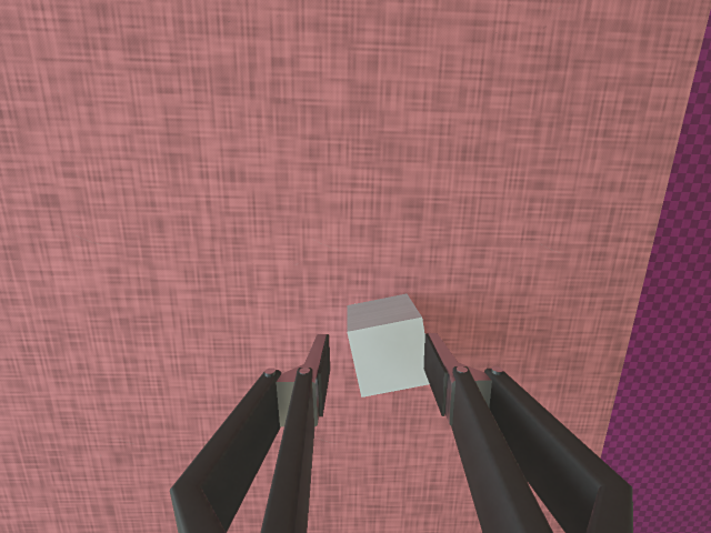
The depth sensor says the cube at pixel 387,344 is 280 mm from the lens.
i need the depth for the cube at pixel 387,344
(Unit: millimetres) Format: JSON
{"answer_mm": 280}

